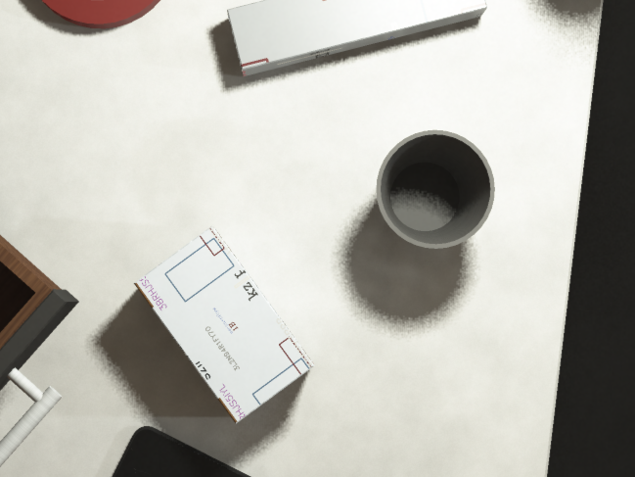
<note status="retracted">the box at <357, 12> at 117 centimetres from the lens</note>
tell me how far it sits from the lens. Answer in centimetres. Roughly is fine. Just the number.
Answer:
133
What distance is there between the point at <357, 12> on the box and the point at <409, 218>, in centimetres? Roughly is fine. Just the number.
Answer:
15
